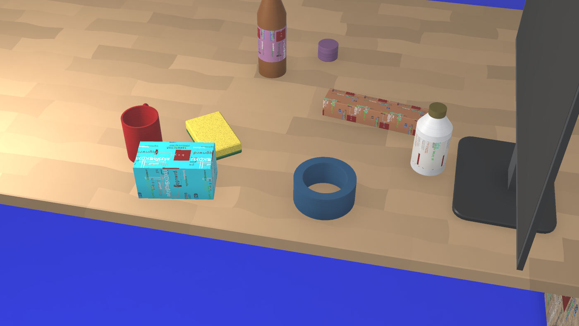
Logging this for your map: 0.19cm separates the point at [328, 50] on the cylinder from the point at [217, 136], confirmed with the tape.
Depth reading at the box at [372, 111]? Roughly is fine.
Its depth is about 131cm.
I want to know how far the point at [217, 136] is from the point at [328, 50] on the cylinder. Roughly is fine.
0.19cm can't be right. It looks like about 36cm.
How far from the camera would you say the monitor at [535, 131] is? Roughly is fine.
94cm, roughly.
